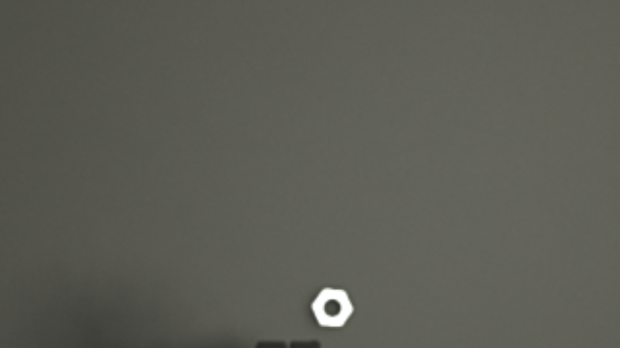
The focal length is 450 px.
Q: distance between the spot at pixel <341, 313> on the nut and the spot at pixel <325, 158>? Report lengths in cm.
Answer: 8.1 centimetres
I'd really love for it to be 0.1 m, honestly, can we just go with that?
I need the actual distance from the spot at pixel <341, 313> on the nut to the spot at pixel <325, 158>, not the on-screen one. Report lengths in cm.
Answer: 8.1 centimetres
